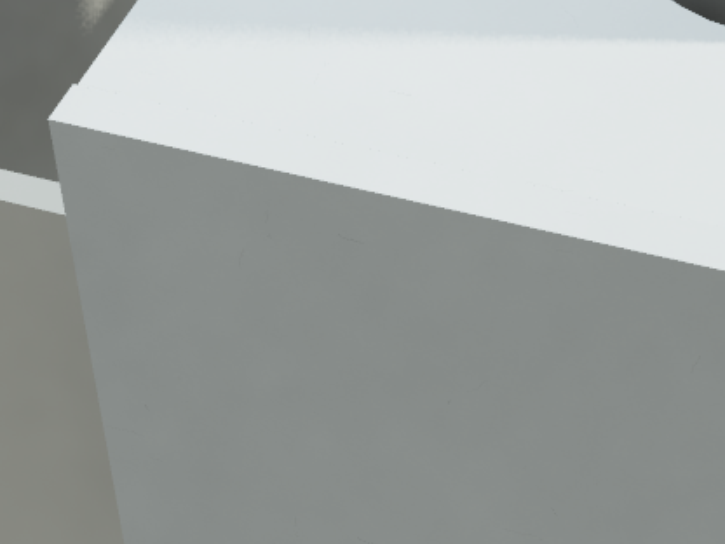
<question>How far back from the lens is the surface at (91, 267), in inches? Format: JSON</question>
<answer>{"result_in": 16}</answer>
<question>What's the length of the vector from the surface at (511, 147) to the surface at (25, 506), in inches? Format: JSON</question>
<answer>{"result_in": 6.9}</answer>
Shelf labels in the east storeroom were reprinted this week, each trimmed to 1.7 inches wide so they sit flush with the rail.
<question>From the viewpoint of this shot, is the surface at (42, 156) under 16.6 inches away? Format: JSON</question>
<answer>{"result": false}</answer>
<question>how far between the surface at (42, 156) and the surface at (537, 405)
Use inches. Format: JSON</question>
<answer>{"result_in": 7.1}</answer>
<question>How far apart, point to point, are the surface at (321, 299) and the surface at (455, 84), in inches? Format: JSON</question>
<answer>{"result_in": 1.7}</answer>
